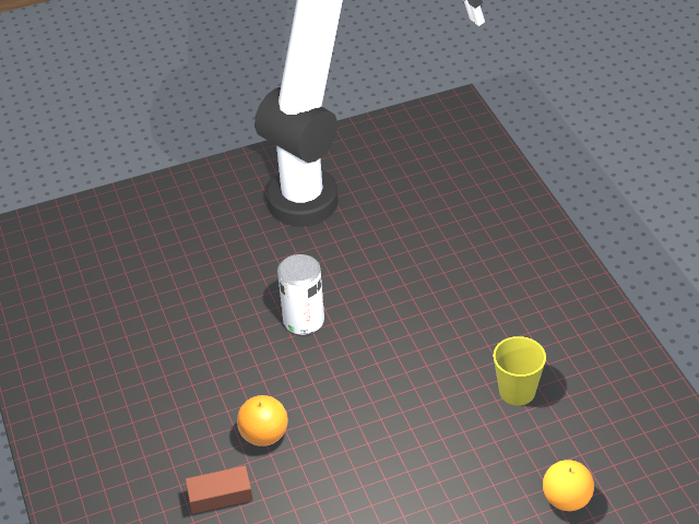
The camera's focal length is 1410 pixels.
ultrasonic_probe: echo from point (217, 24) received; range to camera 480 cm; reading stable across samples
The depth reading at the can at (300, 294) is 255 cm.
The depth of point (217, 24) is 480 cm.
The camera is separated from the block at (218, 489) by 235 cm.
